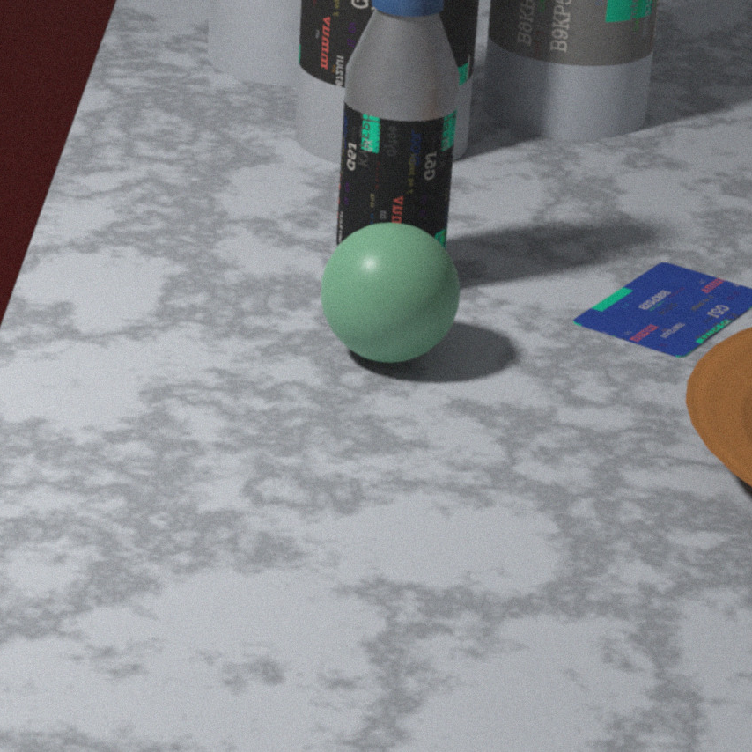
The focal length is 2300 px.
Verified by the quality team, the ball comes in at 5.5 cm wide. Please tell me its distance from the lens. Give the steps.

True size = 5.5 cm, as given
Edges: (321, 292), (459, 292)
Size in pixels = 459 - 321 = 138 px
Depth = focal length × true size / size in pixels = 2300 × 5.5 / 138 = 91.7 cm
